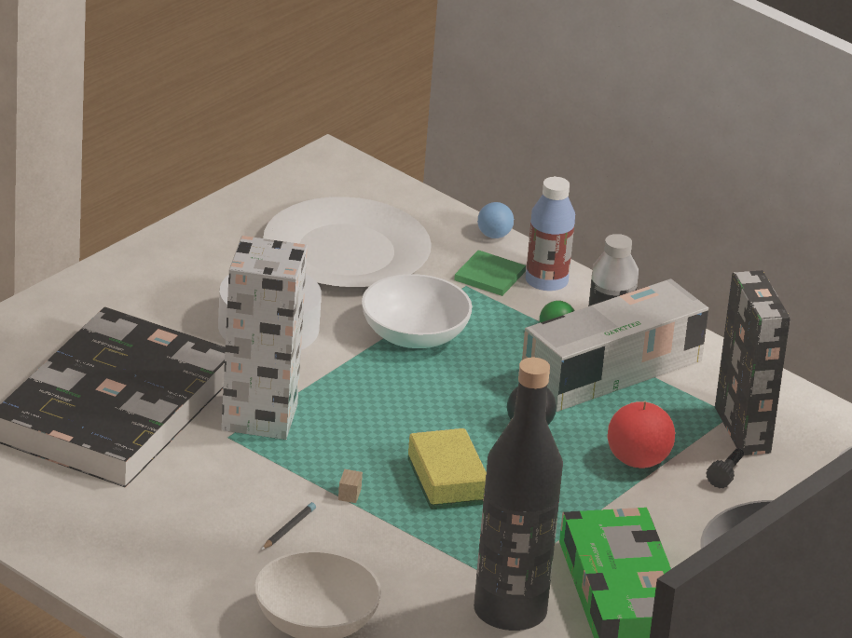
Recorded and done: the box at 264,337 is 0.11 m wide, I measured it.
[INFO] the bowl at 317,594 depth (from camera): 5.53 m
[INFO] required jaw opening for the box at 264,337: 0.11 m
